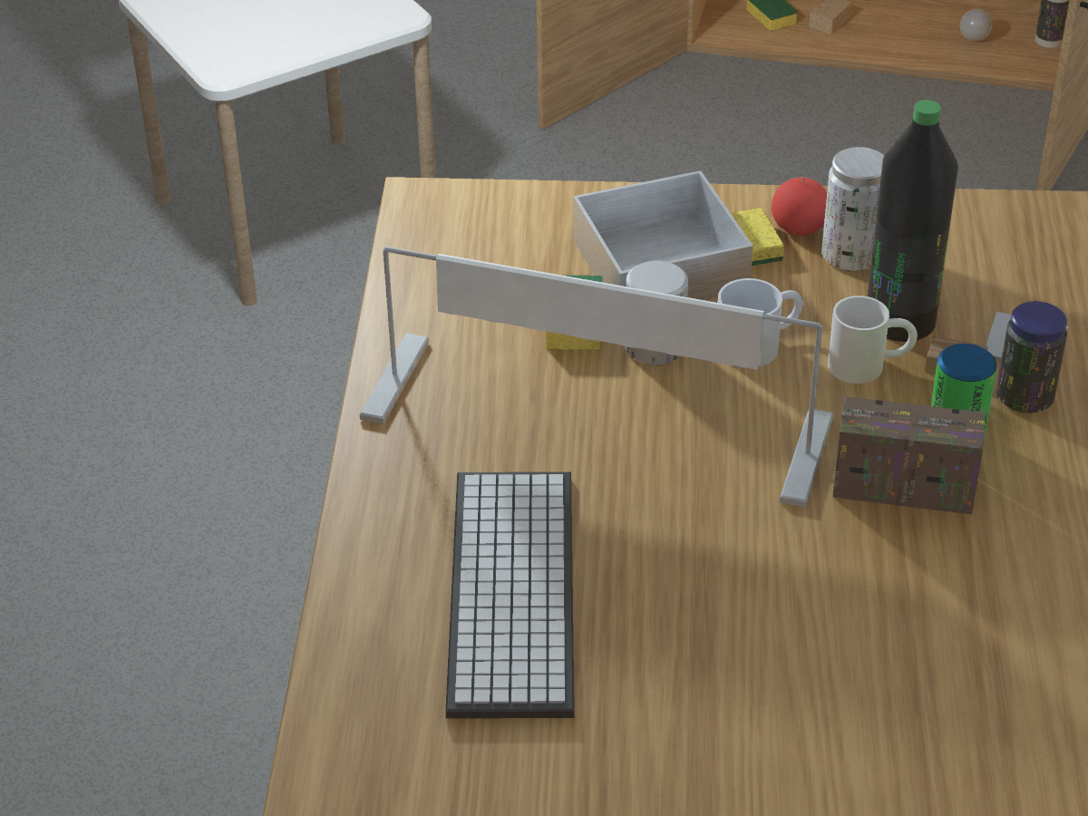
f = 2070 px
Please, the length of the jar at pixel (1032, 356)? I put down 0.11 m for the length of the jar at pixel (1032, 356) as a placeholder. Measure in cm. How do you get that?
Distance ≈ 241.8 cm
Edges: (1022, 412), (1042, 302)
Apparent size = √((1042 − 1022)² + (412 − 302)²) = 112 px
Real size = distance × apparent size ÷ focal length = 241.8 × 112 ÷ 2070 = 13.1 cm
